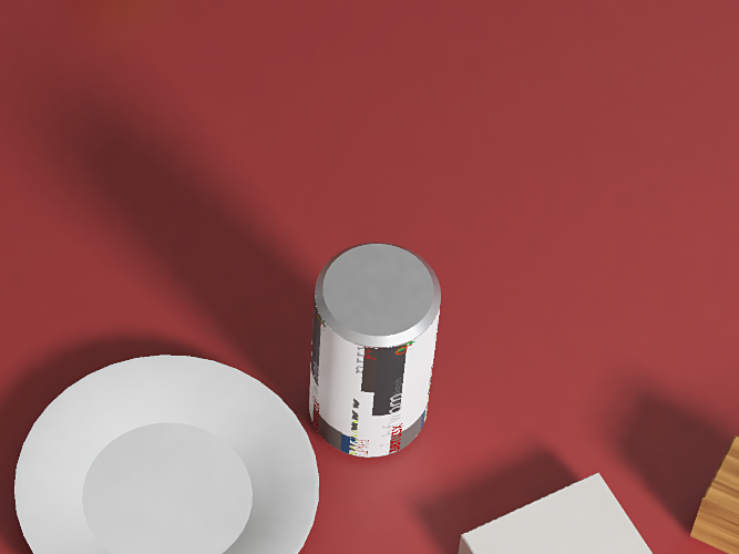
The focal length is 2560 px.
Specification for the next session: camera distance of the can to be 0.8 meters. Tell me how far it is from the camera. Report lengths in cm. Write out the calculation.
Real size ≈ 6.4 cm
Opposite edges: (312, 344), (434, 354)
Size in pixels = √((434 − 312)² + (354 − 344)²) = 122 px
Distance = focal length × real size / size in pixels = 2560 × 6.4 / 122 = 134.3 cm
